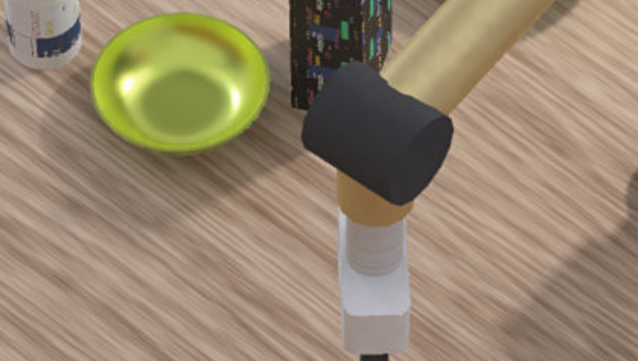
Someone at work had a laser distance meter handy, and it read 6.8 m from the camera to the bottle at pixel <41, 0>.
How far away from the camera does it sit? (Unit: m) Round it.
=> 6.8 m.
